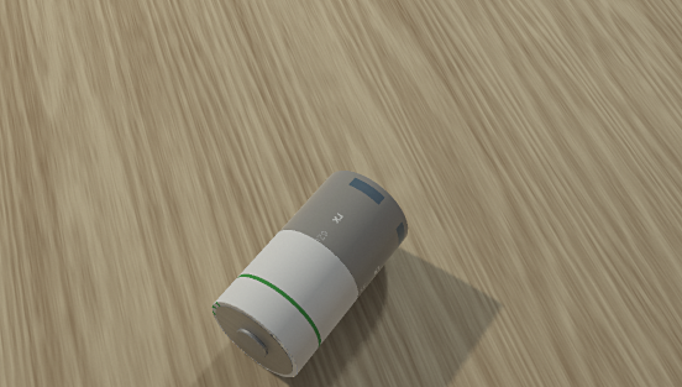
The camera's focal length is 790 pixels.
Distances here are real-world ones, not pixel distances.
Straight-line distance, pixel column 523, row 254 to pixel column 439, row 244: 3 centimeters.
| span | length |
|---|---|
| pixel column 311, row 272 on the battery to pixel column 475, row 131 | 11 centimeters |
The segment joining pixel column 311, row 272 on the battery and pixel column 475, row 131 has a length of 11 centimeters.
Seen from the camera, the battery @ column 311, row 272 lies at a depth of 24 centimeters.
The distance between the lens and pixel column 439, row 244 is 28 centimeters.
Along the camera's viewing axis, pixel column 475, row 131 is 31 centimeters out.
